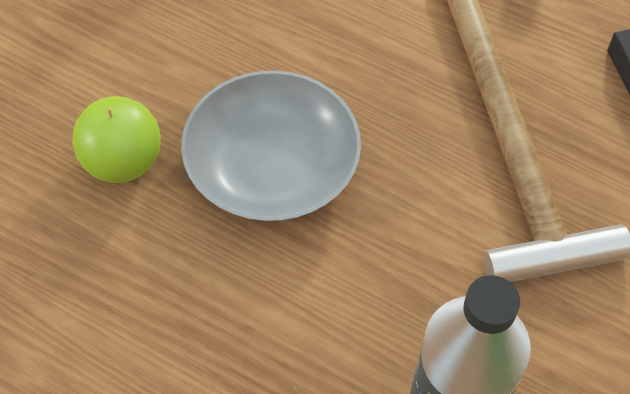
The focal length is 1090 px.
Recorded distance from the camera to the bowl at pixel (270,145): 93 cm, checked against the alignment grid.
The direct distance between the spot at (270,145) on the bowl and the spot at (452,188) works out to 15.9 cm.
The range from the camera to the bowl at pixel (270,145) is 93 cm.
